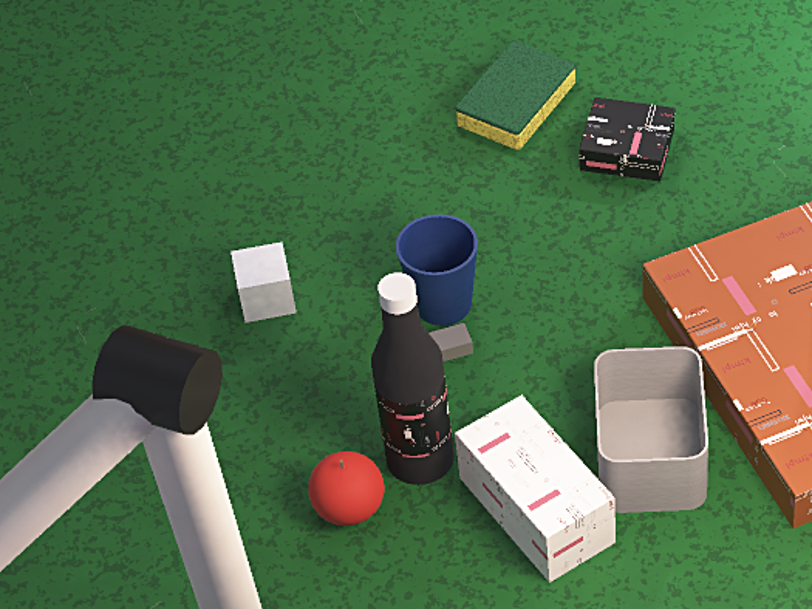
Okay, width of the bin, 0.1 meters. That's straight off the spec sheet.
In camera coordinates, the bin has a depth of 2.09 meters.
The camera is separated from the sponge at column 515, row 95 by 2.33 meters.
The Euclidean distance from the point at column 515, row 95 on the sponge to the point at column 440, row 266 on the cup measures 0.24 meters.
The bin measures 0.1 meters across.
